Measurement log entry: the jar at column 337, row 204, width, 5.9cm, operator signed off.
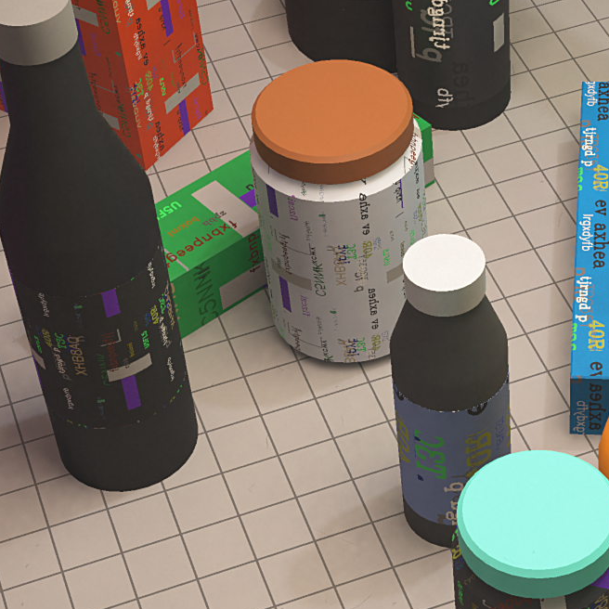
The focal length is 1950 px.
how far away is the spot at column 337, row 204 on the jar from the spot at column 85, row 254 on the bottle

9.7cm

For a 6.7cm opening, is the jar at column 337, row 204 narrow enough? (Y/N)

Y

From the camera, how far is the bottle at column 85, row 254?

60.8cm

